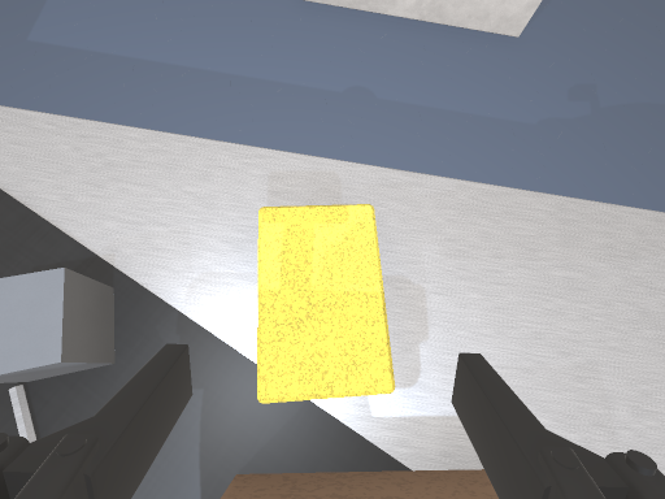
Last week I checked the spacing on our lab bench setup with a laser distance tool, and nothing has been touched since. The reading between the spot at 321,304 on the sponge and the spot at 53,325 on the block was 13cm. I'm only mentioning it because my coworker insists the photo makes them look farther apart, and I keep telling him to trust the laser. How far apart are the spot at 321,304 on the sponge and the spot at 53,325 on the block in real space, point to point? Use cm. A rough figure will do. 13cm
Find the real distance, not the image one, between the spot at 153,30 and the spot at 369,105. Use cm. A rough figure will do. 83cm
